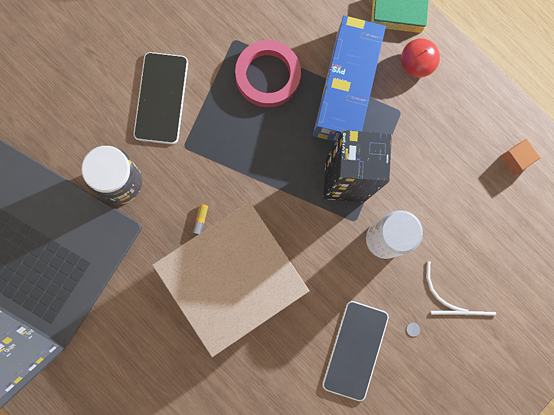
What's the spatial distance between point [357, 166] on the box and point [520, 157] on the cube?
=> Taking depth into account, point [357, 166] on the box and point [520, 157] on the cube are 345 millimeters apart.
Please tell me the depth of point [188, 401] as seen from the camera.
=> The distance from the camera to point [188, 401] is 1073 millimeters.
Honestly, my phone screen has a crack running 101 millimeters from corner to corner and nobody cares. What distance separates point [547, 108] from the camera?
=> The camera sees point [547, 108] at a depth of 2082 millimeters.
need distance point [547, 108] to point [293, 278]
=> Measured point to point, point [547, 108] and point [293, 278] are 1406 millimeters apart.
